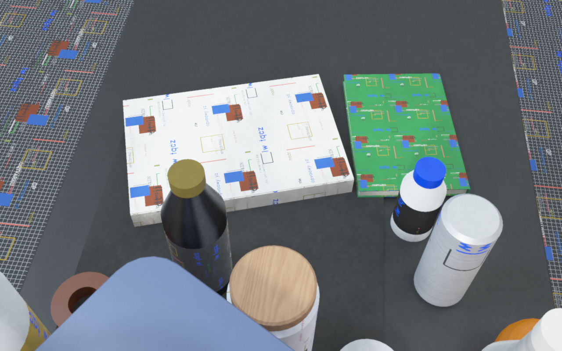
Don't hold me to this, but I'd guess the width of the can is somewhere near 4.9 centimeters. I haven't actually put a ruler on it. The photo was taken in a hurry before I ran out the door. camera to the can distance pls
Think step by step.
Real size ~ 5.1 cm
Endpoints: (430, 235), (481, 265)
Apparent size = sqrt((481 - 430)**2 + (265 - 235)**2) = 59 px
Focal length ~ 600 px
Distance = focal length * real size / apparent size = 600 * 5.1 / 59 = 51.9 cm
